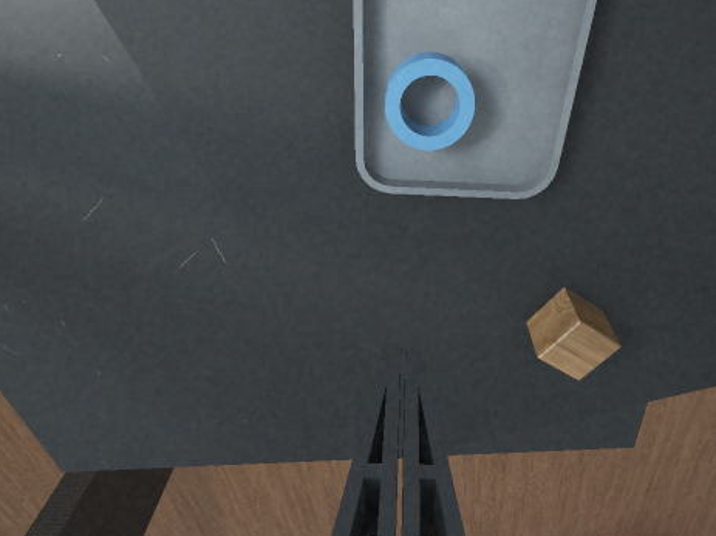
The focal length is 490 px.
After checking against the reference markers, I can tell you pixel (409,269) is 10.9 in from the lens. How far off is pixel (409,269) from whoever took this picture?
10.9 in
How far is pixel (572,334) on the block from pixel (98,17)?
10.6 in
